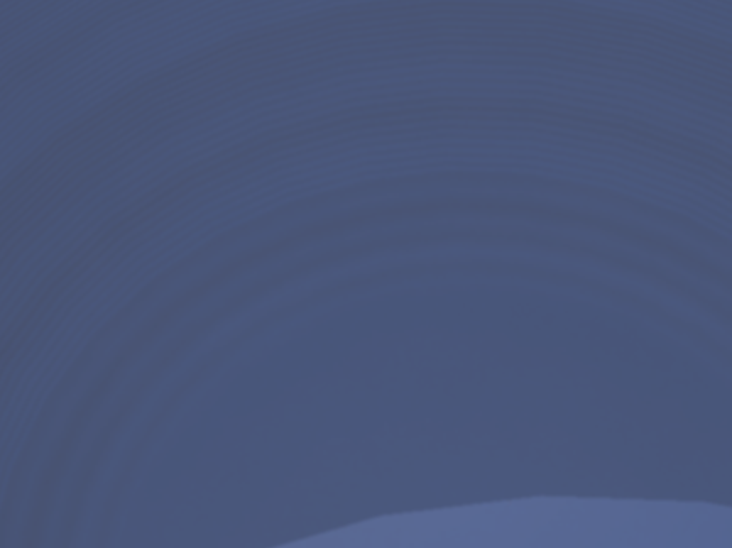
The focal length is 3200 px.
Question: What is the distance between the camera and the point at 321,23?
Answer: 0.303 meters

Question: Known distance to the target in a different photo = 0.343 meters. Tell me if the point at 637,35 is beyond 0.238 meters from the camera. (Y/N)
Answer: Y

